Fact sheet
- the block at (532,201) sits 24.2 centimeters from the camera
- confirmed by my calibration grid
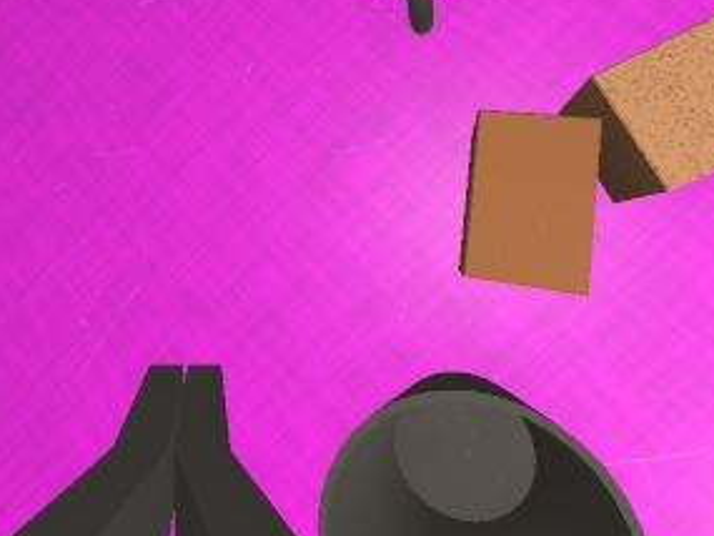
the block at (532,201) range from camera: 24.2 centimeters
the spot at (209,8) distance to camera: 30.9 centimeters
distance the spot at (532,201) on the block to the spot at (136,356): 21.1 centimeters
